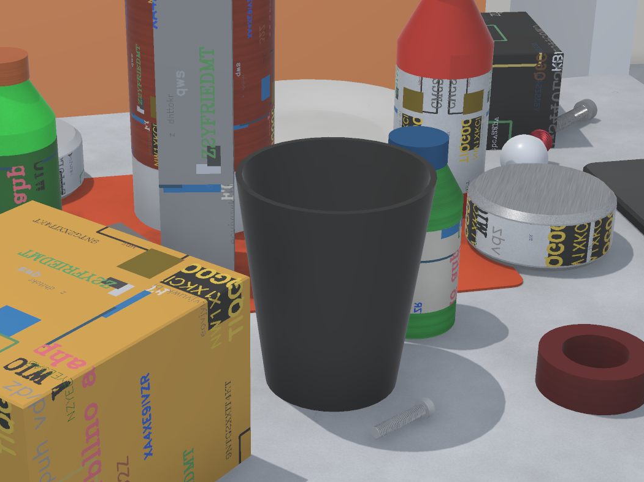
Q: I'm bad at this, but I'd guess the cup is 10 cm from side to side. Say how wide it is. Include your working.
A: Distance from the camera ≈ 60.7 cm
Endpoints: (247, 256), (414, 289)
Apparent span = √((414 - 247)² + (289 - 256)²) = 170 px
Focal length ≈ 1330 px
Actual span = distance from the camera × apparent span / focal length = 60.7 × 170 / 1330 = 7.8 cm
